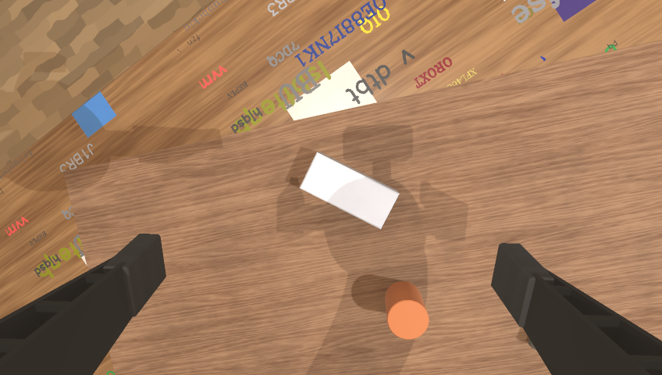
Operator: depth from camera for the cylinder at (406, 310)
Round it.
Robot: ~33 cm
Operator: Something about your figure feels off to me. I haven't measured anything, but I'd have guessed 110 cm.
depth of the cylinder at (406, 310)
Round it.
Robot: ~33 cm
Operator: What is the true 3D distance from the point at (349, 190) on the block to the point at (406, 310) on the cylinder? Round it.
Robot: ~12 cm
